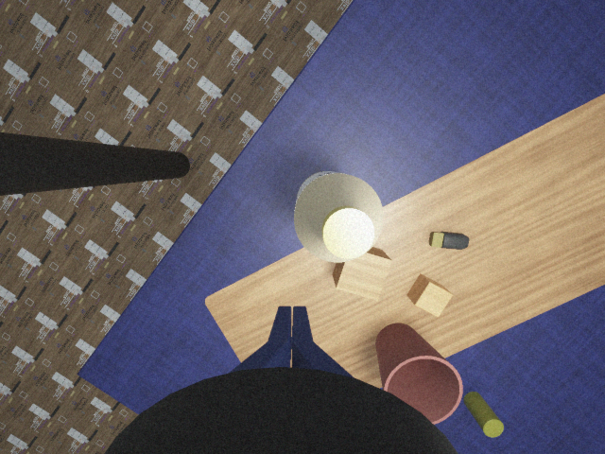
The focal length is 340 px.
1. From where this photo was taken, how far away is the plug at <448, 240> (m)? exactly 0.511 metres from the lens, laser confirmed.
0.511 metres
